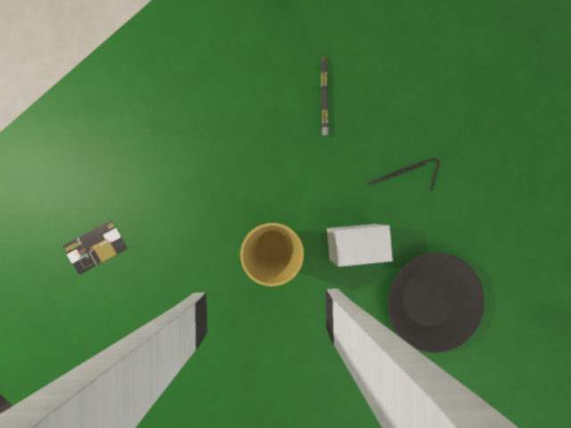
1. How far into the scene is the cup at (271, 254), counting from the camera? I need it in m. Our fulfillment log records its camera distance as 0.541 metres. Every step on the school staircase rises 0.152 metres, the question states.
0.541 metres
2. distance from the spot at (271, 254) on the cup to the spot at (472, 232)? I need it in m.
0.495 metres
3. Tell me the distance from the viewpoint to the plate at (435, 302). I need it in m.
0.563 metres
